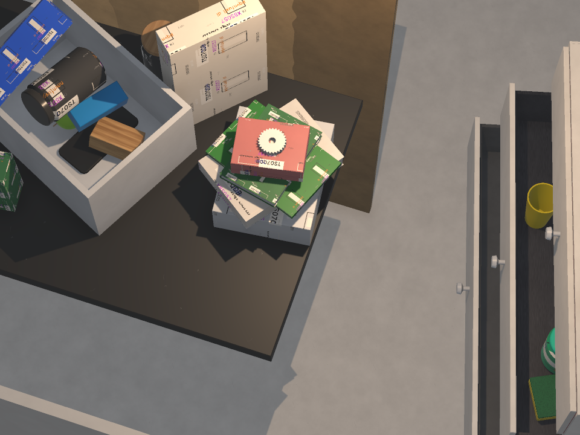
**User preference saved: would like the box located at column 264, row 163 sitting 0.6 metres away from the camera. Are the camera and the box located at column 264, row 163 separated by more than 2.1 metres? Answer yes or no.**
Yes.

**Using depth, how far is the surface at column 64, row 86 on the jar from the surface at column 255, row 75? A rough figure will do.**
Approx. 0.4 metres.

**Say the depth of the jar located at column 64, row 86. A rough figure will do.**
Approx. 2.7 metres.

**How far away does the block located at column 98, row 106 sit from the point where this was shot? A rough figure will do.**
Approx. 2.8 metres.

